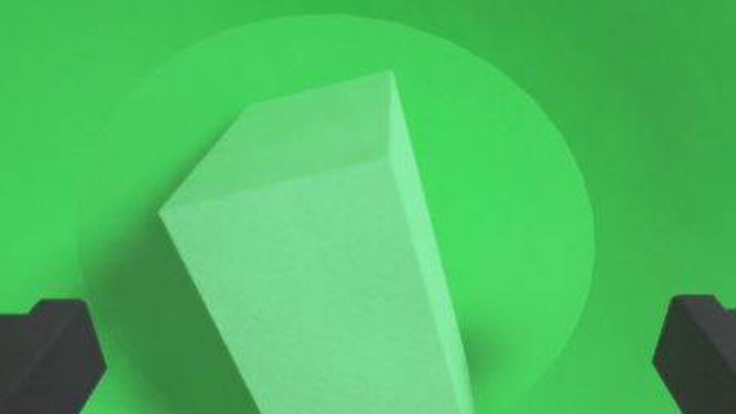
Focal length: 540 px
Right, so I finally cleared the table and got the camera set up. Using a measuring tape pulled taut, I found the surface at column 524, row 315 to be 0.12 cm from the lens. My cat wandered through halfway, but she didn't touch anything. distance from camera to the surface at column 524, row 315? Roughly 0.12 m. The 0.12 cm figure must have the wrong number or unit.
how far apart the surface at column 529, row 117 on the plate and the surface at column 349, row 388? 0.06 m
